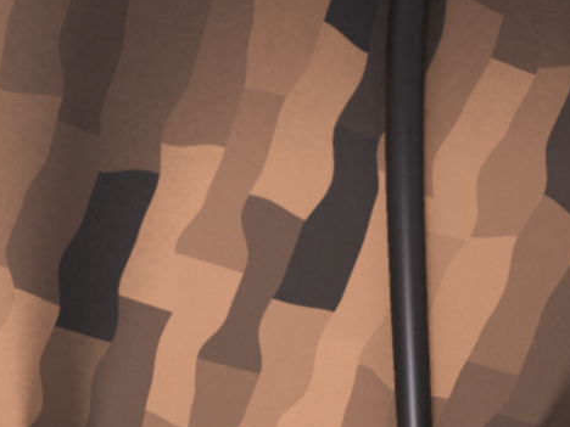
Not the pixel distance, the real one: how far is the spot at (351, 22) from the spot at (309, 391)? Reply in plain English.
Taking depth into account, the spot at (351, 22) and the spot at (309, 391) are 7.1 centimetres apart.
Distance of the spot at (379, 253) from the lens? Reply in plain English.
The spot at (379, 253) sits 11.4 centimetres from the camera.
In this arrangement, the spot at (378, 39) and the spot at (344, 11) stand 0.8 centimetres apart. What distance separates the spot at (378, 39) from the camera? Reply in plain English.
The distance from the camera to the spot at (378, 39) is 11 centimetres.
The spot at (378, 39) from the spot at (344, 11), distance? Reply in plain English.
The segment joining the spot at (378, 39) and the spot at (344, 11) has a length of 0.8 centimetres.
